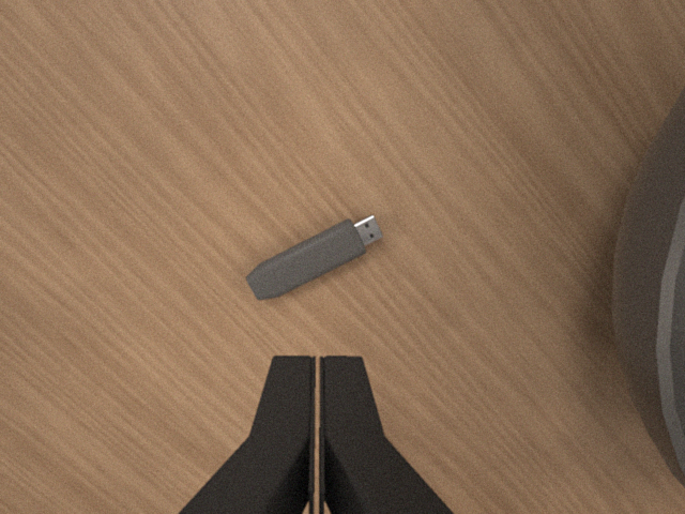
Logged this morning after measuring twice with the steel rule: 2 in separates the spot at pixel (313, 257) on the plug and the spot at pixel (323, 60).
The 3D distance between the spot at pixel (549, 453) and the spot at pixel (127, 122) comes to 6 in.
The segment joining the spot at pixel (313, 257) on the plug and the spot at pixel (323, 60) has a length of 2 in.
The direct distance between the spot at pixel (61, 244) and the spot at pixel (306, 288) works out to 3 in.
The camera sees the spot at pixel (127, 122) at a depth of 5 in.
